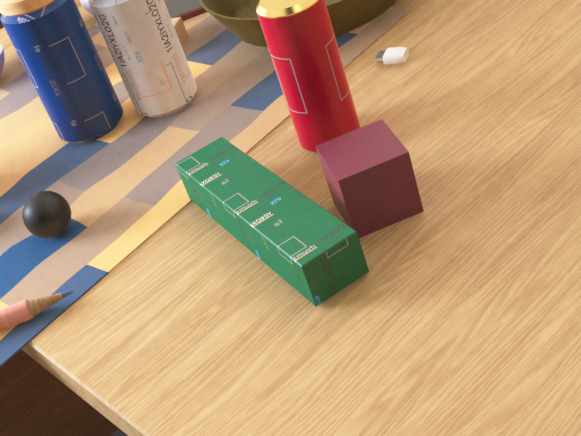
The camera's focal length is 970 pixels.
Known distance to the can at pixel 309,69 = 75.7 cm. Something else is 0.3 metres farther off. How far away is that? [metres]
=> That would be 1.057 metres.
